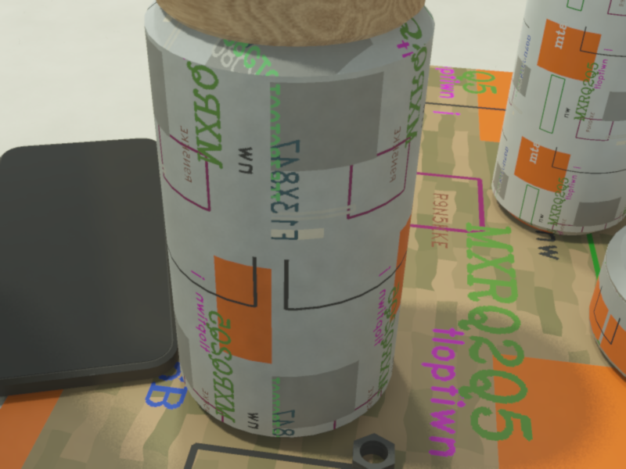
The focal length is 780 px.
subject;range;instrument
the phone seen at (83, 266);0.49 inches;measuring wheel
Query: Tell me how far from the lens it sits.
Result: About 12.2 inches, going by the photo. Is 0.49 inches a typo?
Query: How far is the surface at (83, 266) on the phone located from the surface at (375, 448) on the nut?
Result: My estimate is 5.4 inches.
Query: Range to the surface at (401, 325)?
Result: Close to 11.8 inches.
